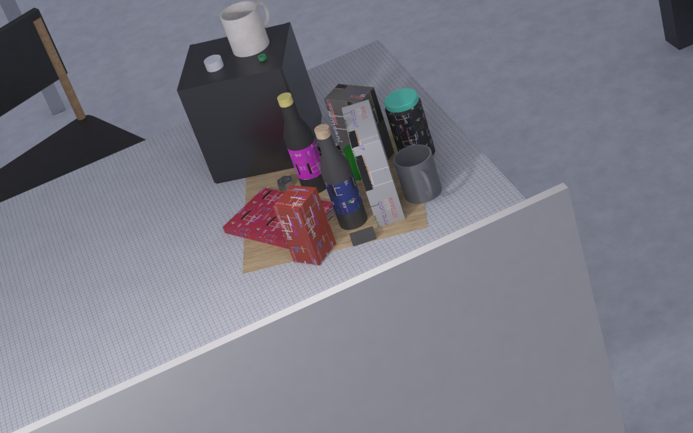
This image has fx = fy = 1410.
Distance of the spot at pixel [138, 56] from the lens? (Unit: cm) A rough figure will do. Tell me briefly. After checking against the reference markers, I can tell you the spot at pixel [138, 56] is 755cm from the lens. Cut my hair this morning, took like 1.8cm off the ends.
That's 755cm.
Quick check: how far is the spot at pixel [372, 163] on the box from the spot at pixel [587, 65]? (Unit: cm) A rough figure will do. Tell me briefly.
Straight line: 285cm.
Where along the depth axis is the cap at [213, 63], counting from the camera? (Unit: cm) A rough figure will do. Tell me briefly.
394cm.
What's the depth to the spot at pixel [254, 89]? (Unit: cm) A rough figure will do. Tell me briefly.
391cm from the camera.
